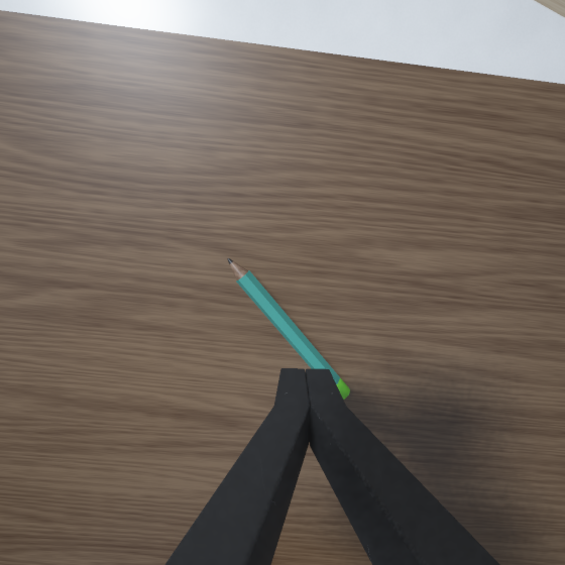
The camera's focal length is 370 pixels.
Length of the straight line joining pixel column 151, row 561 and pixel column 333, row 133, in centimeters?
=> 28.3
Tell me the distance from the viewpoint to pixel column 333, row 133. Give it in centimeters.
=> 18.6
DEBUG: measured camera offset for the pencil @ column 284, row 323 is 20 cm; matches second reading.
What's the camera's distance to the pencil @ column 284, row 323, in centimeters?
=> 20
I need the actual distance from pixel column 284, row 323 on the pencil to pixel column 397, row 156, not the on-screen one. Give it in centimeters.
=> 10.6
